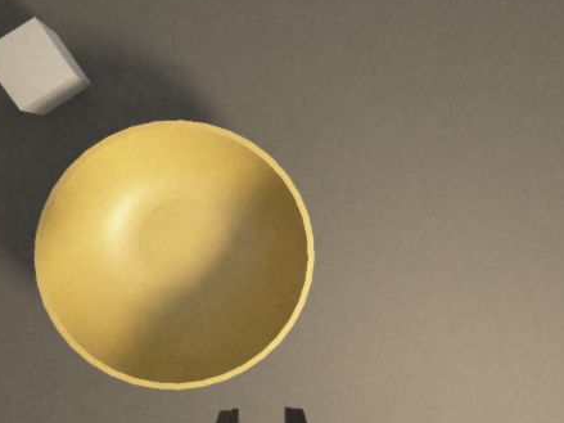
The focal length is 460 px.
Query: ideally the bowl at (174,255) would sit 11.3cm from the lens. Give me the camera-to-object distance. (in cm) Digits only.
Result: 25.8
